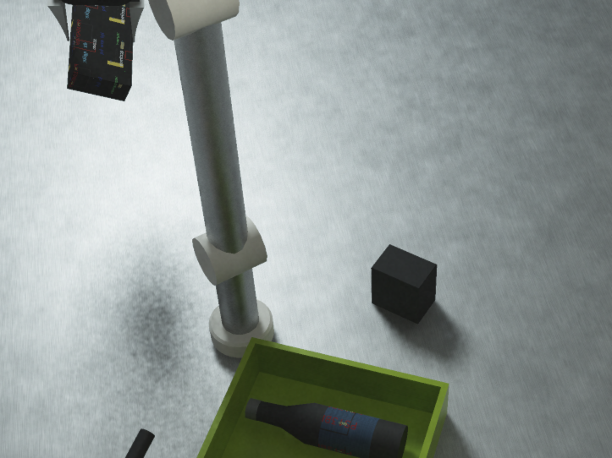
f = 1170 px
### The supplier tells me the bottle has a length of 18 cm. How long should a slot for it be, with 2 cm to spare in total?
20 cm

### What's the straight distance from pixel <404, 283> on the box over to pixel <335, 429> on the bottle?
20 cm

